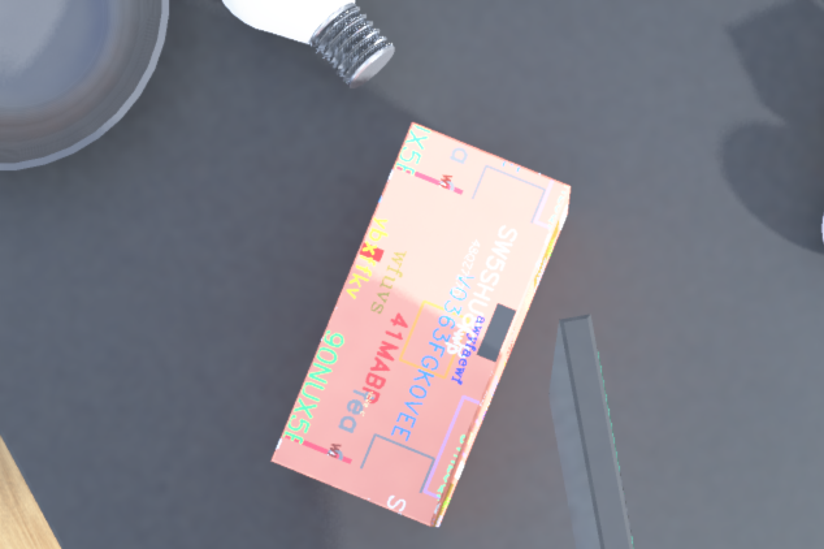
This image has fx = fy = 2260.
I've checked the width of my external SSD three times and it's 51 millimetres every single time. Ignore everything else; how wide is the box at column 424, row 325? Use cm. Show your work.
Depth ~ 88.1 cm
Opposite edges: (342, 291), (507, 358)
Size in the image = sqrt((507 - 342)**2 + (358 - 291)**2) = 178 px
True size = depth * size in the image / focal length = 88.1 * 178 / 2260 = 6.9 cm
